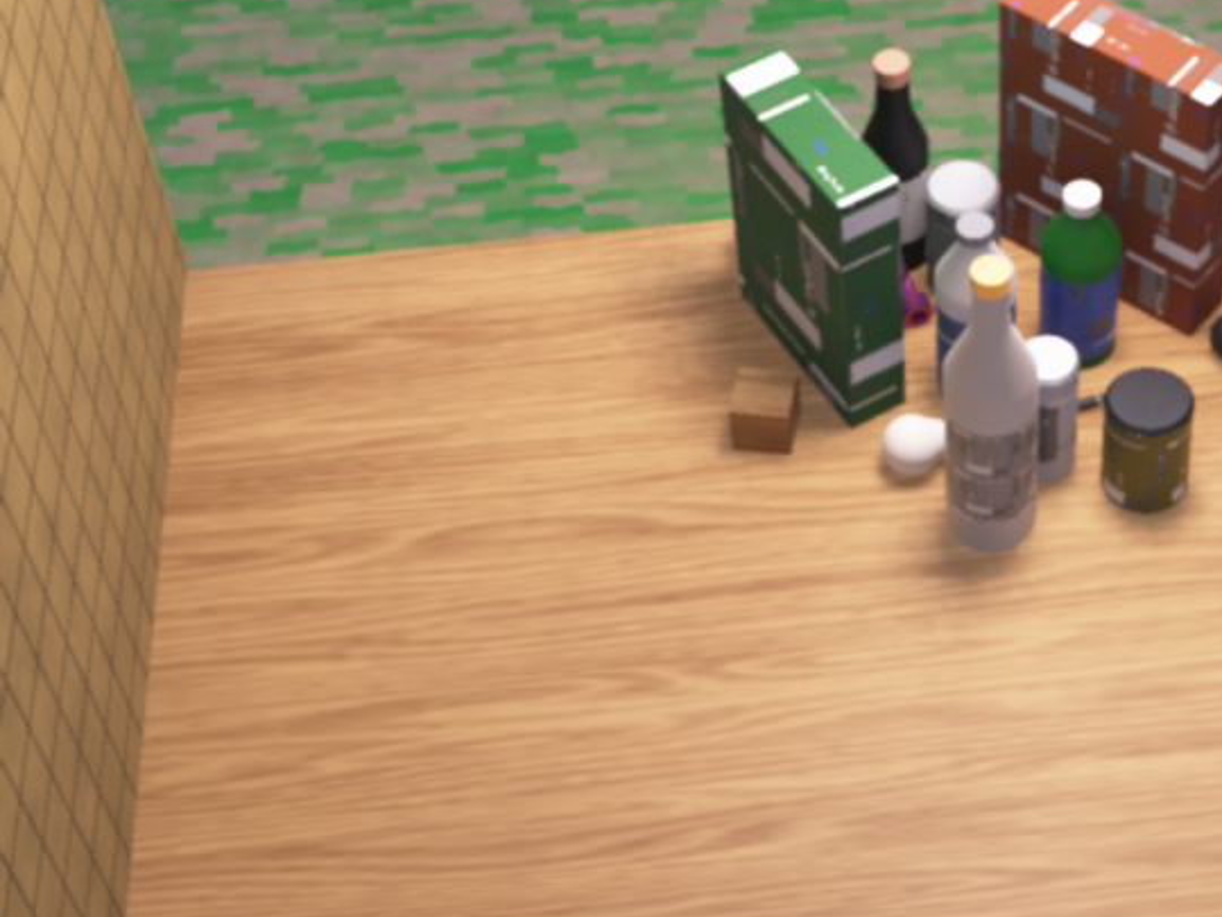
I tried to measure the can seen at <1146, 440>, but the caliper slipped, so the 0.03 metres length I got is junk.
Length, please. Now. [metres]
~0.12 metres
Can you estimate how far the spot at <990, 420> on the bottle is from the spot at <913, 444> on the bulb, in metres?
~0.16 metres
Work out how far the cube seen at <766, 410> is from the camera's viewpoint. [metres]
~2.26 metres
